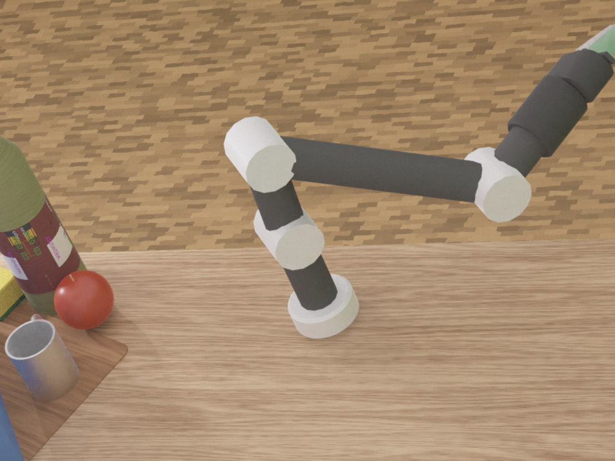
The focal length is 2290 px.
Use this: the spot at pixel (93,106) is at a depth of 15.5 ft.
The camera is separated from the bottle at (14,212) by 9.5 ft.
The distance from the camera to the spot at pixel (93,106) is 15.5 ft.
